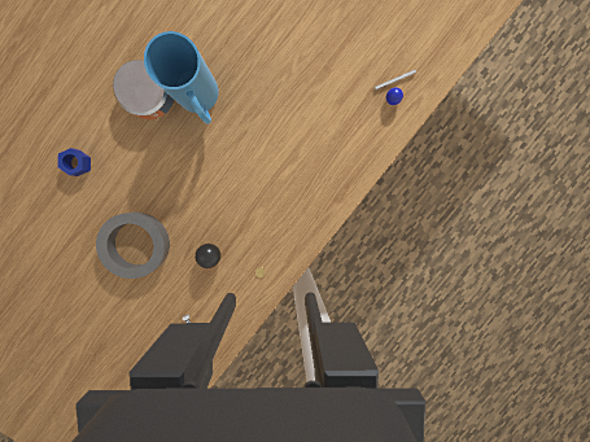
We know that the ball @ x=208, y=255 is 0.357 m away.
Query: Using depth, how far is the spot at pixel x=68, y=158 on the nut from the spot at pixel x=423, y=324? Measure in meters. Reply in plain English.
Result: Straight line: 1.142 metres.
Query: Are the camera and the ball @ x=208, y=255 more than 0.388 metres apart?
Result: no
